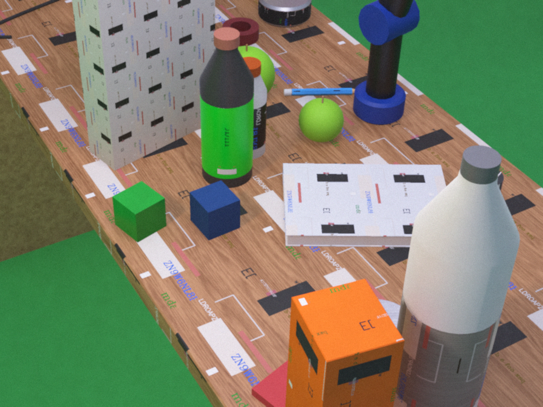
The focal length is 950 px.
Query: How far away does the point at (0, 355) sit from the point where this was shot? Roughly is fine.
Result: 196 centimetres
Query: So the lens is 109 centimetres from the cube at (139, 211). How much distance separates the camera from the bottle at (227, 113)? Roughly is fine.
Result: 112 centimetres
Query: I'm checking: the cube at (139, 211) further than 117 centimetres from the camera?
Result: No
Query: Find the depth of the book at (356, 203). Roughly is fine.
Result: 115 centimetres
